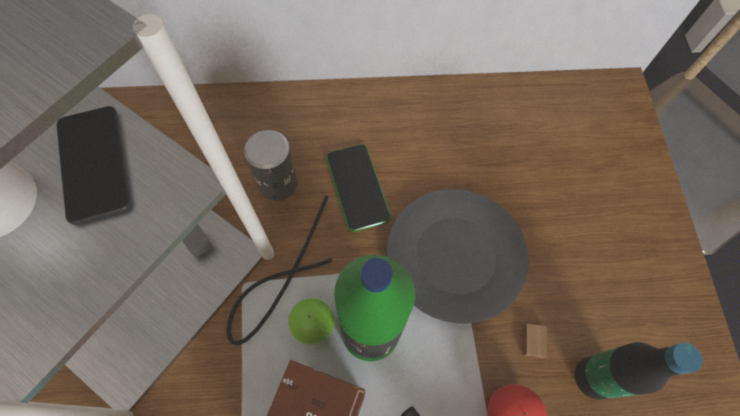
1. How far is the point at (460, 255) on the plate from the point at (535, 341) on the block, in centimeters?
16.9 centimetres
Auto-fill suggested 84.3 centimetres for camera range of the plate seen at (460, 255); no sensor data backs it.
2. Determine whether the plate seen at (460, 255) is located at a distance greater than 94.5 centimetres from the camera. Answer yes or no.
no
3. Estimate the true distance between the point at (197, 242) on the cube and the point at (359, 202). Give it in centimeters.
26.2 centimetres
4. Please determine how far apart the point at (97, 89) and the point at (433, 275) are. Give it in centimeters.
53 centimetres
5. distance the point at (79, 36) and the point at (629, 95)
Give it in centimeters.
91.2 centimetres
